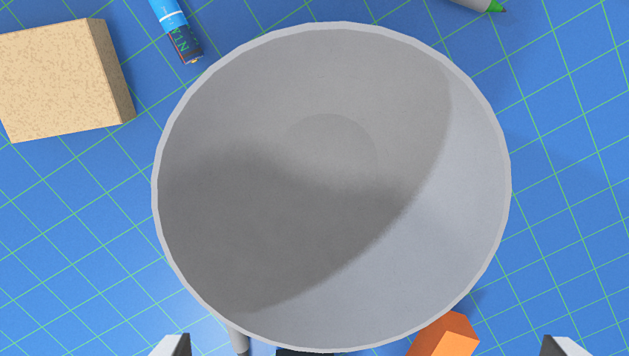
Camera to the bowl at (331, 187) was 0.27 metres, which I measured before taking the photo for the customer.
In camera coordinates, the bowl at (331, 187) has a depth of 0.27 metres.
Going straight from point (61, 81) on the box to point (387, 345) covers 0.3 metres.
